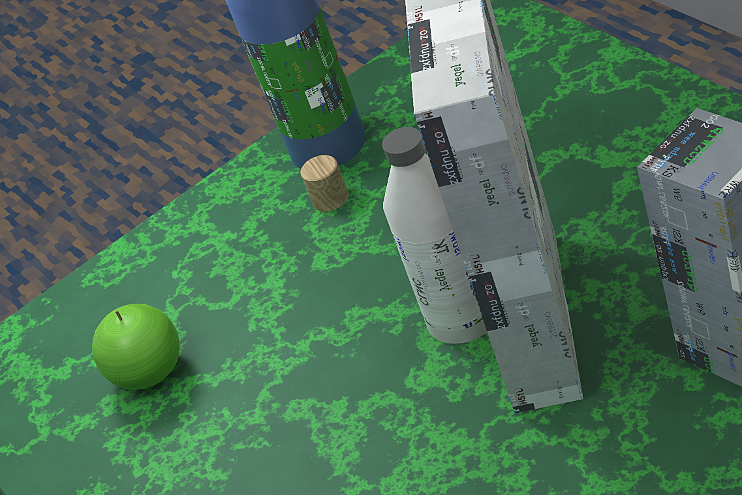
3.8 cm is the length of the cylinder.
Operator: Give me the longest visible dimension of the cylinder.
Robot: It's 3.8 cm long.
